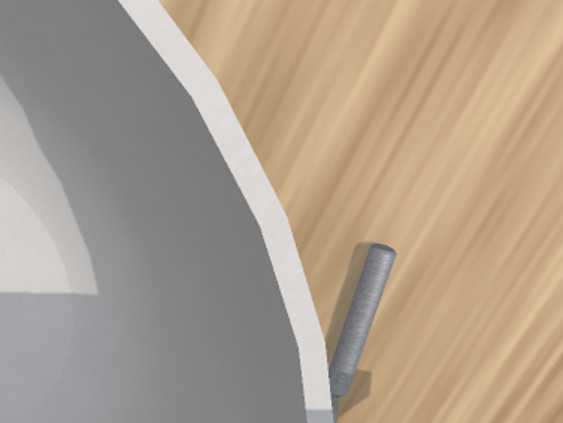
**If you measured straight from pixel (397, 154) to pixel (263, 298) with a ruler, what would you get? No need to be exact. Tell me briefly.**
Close to 2 inches.

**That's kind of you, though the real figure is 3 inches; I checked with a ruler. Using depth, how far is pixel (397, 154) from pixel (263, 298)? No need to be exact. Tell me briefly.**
It's 3 inches.

